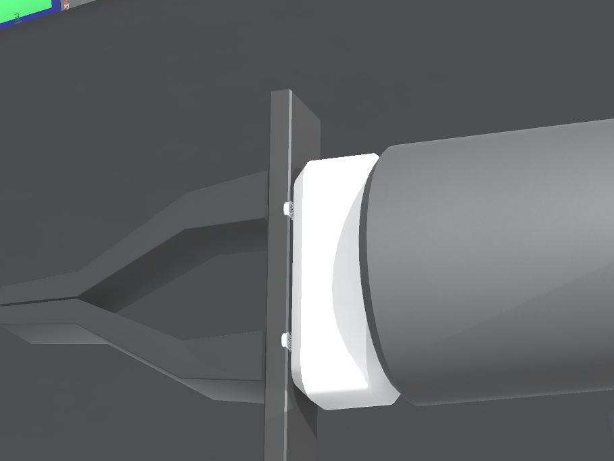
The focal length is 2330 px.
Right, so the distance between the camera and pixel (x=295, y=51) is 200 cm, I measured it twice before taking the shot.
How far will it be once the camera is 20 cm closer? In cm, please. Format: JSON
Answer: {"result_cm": 180}
